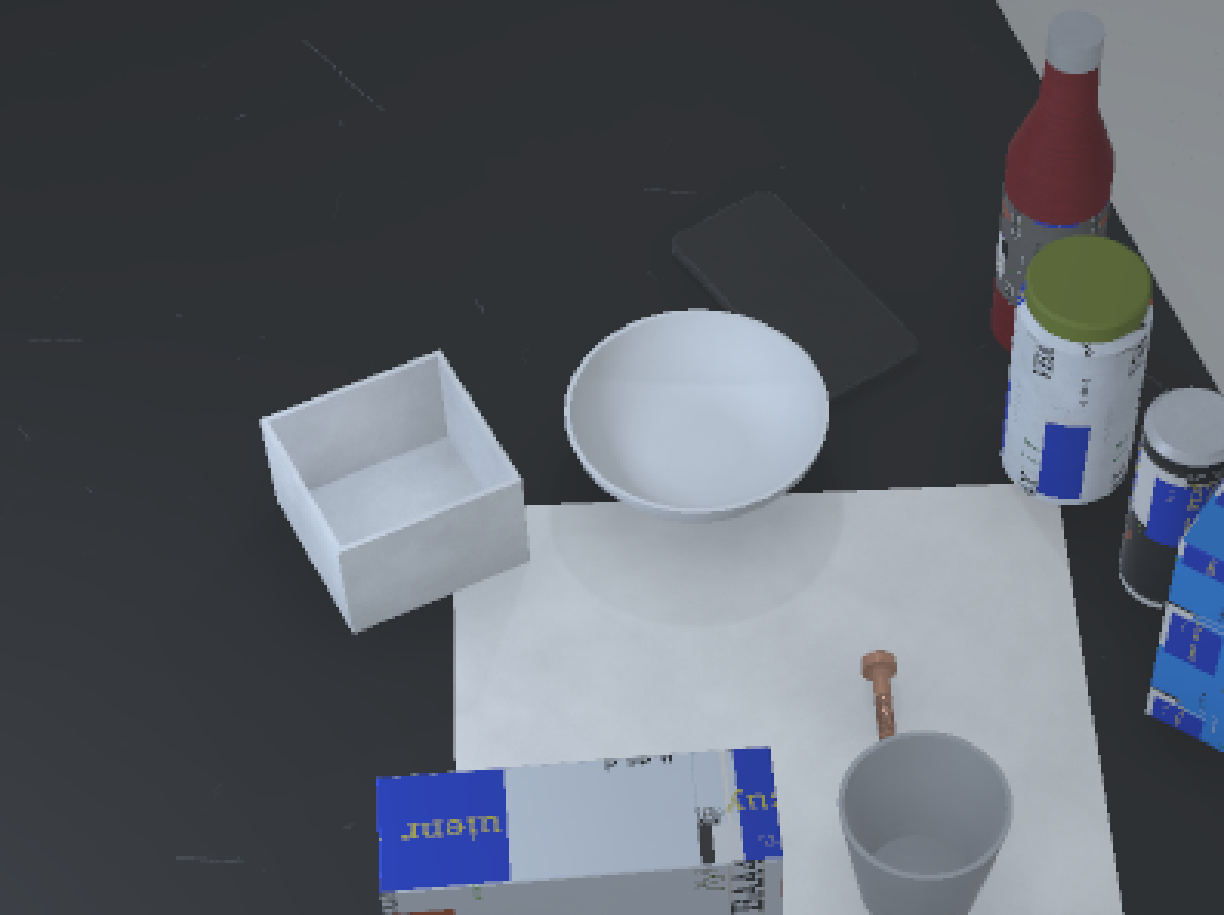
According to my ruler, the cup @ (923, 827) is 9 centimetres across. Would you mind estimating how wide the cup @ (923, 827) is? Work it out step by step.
Actual size ≈ 9.0 cm (from the question)
There's nothing to calculate: the width is 9.0 cm.
